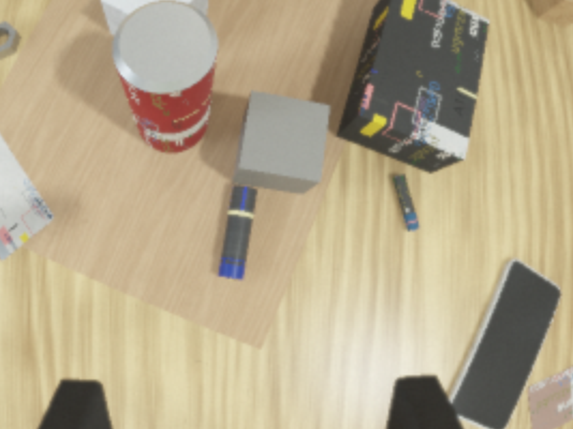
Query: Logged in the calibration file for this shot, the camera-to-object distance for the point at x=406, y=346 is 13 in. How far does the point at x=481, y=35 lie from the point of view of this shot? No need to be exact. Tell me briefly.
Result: The point at x=481, y=35 is at a depth of 12 in.
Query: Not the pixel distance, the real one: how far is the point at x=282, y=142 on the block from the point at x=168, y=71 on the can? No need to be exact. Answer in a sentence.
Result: A straight line from the point at x=282, y=142 on the block to the point at x=168, y=71 on the can would be 4 in long.
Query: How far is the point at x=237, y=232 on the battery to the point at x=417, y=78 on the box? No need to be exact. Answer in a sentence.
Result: A straight line from the point at x=237, y=232 on the battery to the point at x=417, y=78 on the box would be 6 in long.
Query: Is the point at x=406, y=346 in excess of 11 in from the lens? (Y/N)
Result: Y
